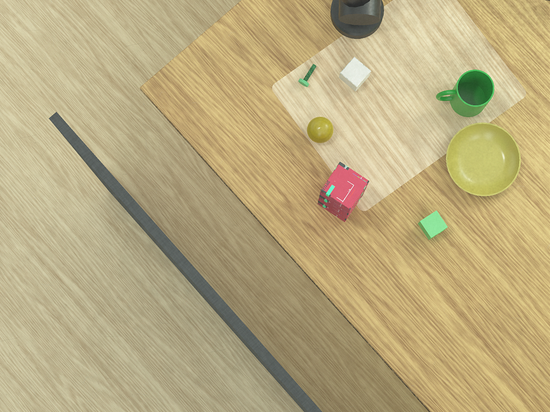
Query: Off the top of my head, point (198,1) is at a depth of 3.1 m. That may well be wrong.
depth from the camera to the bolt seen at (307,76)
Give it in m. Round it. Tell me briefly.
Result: Estimated at 2.9 m.
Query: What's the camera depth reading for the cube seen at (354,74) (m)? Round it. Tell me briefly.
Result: It's 2.9 m away.
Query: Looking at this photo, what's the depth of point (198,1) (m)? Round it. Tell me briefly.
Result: Roughly 3.7 m from the viewpoint.
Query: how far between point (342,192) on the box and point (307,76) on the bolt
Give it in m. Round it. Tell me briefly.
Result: Roughly 0.3 m.
